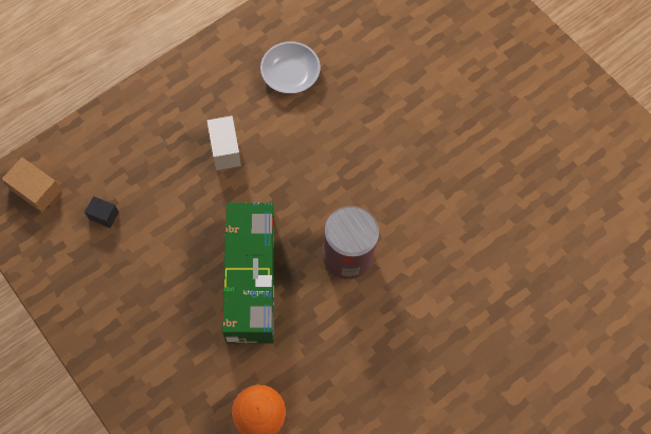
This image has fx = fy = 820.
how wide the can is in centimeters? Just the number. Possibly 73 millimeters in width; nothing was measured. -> 6.8
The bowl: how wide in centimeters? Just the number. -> 9.5
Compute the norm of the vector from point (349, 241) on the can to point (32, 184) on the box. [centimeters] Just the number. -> 48.8
